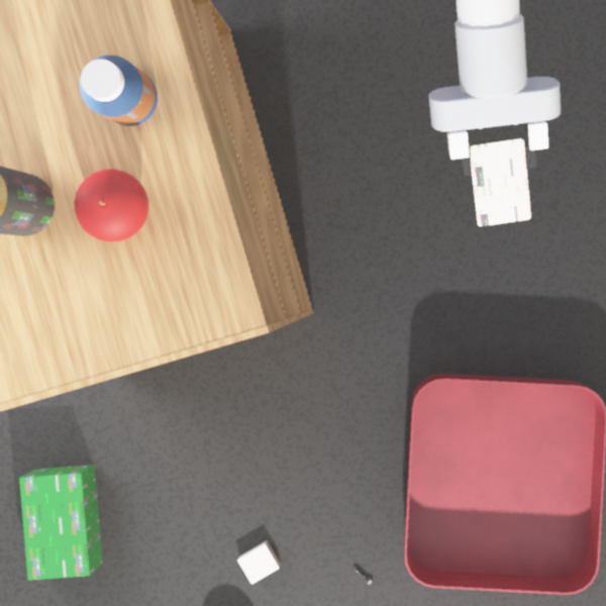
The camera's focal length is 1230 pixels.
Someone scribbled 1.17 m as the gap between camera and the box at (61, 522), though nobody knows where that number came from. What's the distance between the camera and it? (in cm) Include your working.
Real size ≈ 9.2 cm
Opposite edges: (23, 525), (98, 519)
Size in pixels = √((98 − 23)² + (525 − 519)²) = 75 px
Distance = focal length × real size ÷ size in pixels = 1230 × 9.2 ÷ 75 = 150.9 cm
